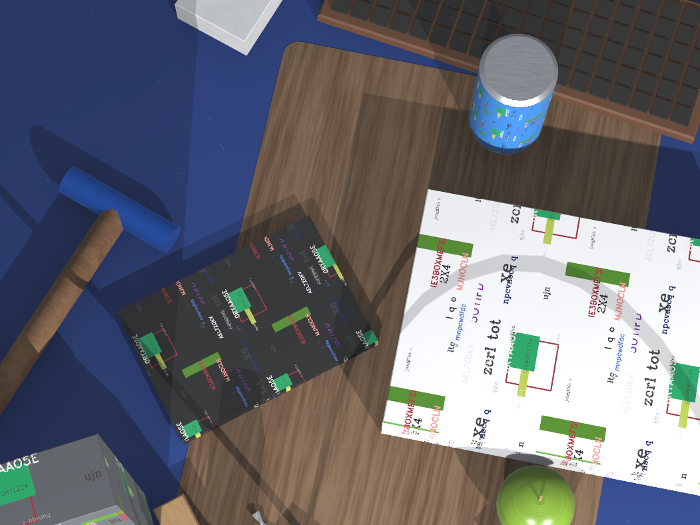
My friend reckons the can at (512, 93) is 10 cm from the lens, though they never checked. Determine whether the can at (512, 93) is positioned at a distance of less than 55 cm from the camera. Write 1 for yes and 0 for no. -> 0
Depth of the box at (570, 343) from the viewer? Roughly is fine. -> around 138 cm
